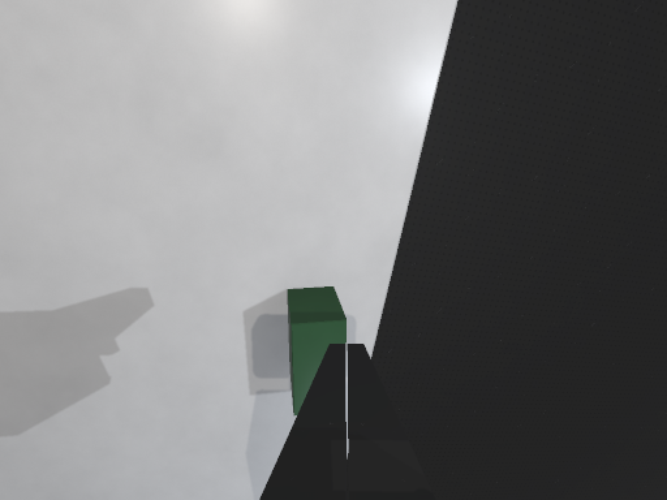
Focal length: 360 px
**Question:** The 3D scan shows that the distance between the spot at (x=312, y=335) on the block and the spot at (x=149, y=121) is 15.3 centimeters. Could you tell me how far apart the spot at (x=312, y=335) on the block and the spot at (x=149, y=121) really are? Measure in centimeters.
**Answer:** 15.3 centimeters

